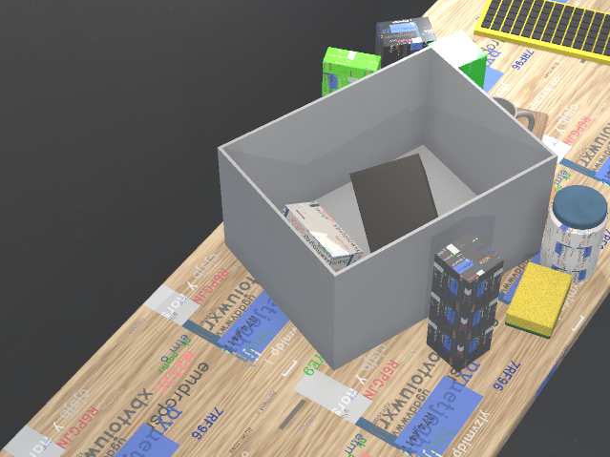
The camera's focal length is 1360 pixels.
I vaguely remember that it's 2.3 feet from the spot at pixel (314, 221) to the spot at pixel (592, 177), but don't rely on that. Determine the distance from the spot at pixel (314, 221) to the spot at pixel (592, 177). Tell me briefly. Straight line: 1.6 feet.
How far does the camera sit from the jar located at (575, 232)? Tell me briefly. It's 6.6 feet away.
